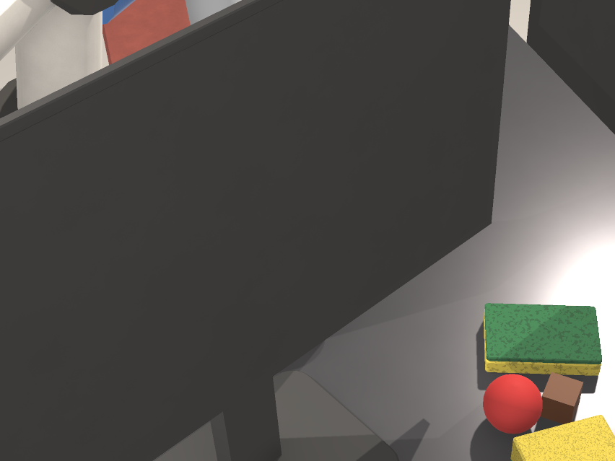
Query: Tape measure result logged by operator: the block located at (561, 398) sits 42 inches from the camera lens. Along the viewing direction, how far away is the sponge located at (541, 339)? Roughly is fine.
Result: 44 inches.
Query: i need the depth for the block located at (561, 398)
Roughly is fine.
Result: 42 inches from the camera.
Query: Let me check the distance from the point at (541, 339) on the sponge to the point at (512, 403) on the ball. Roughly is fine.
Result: 4 inches
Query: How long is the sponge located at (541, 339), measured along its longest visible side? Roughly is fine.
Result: 4 inches.
